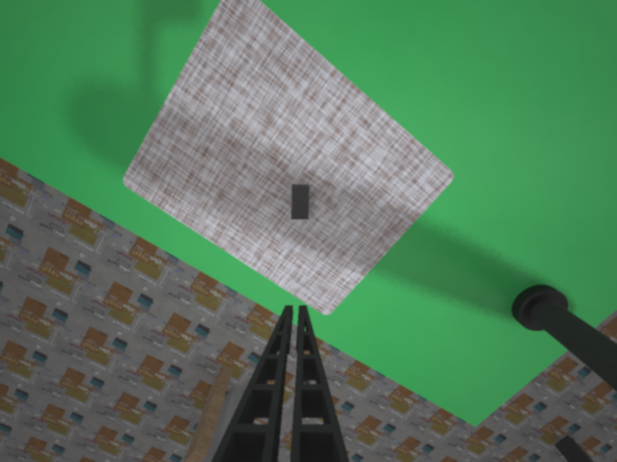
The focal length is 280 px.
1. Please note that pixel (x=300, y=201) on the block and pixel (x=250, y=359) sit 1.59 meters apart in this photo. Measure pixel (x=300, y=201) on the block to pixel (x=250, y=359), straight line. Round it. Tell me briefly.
1.59 meters
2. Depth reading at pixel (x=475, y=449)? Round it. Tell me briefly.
Depth: 2.03 meters.
